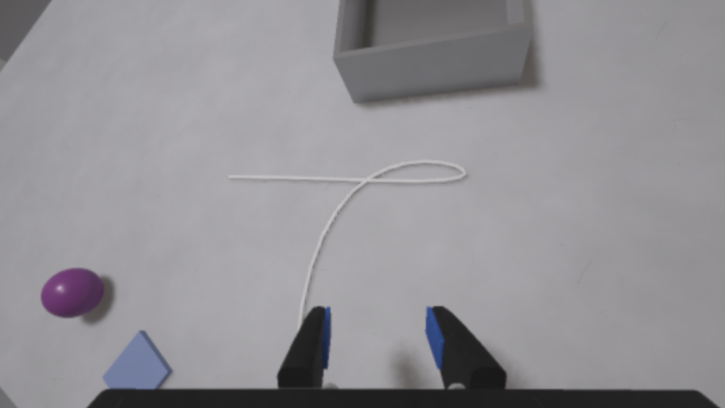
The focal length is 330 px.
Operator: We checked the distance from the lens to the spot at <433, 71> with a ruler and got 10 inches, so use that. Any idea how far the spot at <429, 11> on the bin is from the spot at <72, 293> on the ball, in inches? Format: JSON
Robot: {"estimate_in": 15.4}
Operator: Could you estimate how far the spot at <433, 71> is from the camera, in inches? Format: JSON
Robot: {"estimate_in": 10}
